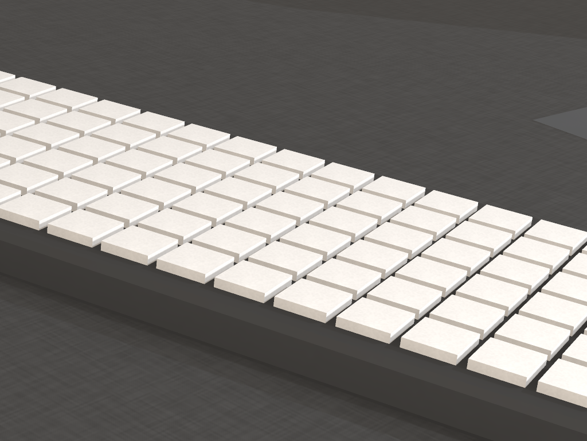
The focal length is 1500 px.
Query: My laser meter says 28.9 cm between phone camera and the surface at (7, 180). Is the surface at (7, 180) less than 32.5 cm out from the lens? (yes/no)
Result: Yes
